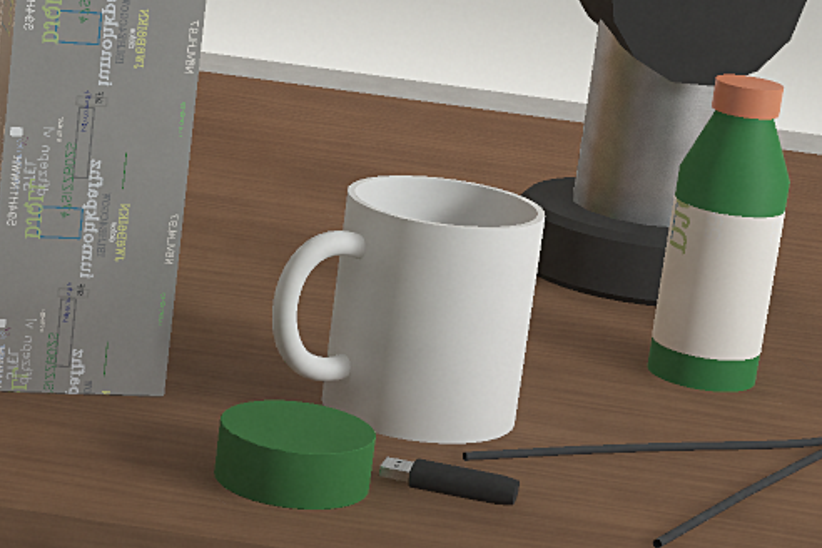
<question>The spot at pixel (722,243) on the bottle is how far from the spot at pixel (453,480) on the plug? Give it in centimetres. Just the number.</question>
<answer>22.2</answer>
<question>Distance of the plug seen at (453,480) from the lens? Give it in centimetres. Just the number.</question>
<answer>102.9</answer>
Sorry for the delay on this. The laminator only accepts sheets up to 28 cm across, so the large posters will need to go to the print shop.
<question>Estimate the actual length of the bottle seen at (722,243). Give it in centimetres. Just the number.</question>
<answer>14</answer>
